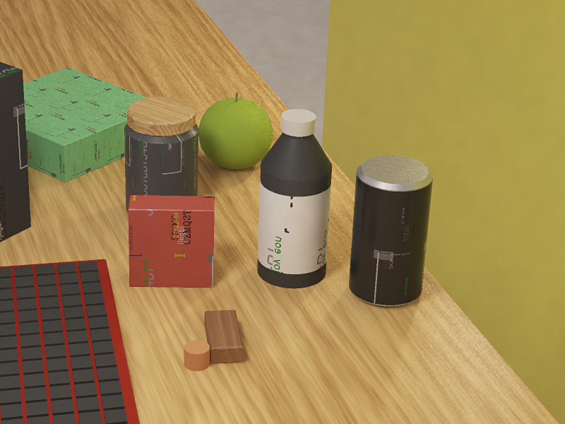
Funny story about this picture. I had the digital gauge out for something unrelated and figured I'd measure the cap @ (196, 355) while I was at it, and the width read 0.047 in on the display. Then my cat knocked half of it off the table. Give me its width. About 0.8 in, going by the photo. Is 0.047 in a typo?
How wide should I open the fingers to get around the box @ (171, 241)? 2.9 in
